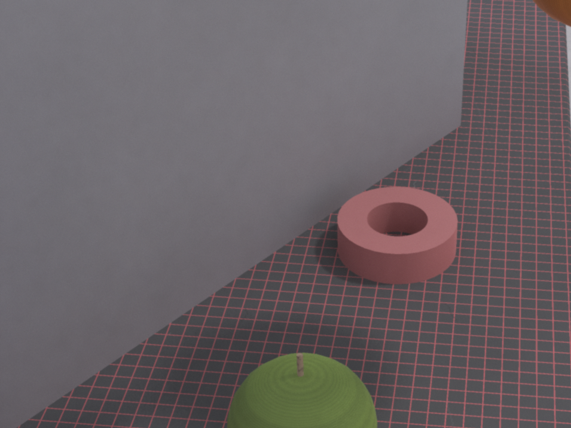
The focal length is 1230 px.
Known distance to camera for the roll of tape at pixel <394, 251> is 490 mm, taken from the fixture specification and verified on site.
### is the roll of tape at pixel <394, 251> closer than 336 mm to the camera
No

